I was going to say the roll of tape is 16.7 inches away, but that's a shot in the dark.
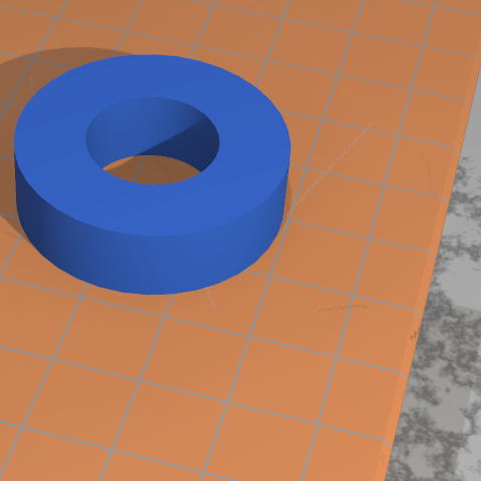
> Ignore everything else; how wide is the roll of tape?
~2.5 inches.
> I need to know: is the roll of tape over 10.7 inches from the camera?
Yes.
